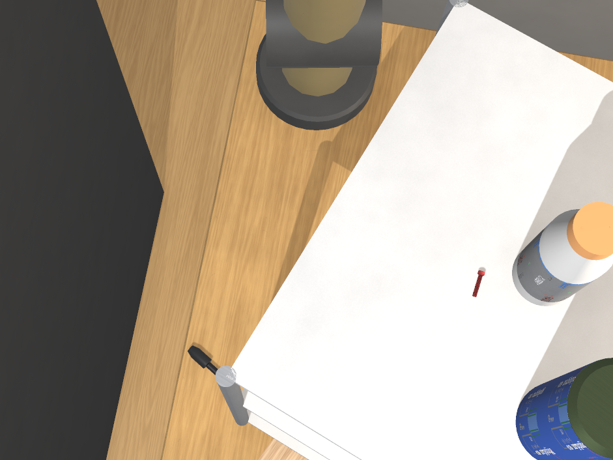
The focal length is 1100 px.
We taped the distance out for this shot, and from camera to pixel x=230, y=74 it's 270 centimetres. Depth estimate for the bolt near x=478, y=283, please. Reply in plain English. The depth is 89.9 centimetres.
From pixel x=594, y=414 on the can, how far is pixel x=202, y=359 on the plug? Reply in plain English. It comes to 71 centimetres.
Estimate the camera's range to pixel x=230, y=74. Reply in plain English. 270 centimetres from the camera.
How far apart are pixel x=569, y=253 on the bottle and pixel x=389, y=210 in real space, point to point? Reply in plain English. I get 18.4 centimetres.
